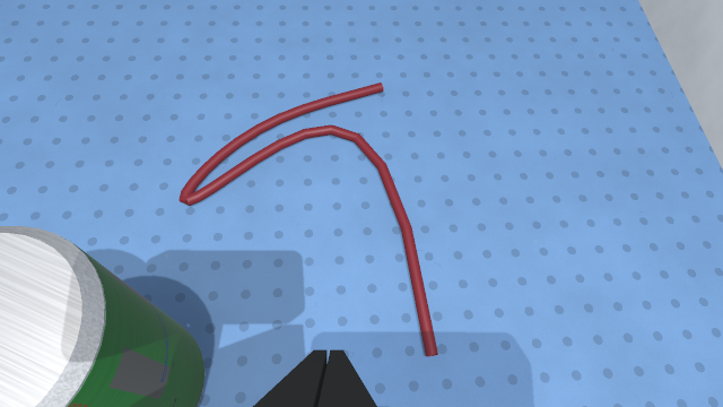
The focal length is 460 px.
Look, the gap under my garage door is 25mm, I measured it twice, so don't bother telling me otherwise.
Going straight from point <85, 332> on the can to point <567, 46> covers 365mm.
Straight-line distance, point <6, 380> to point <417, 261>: 189mm.
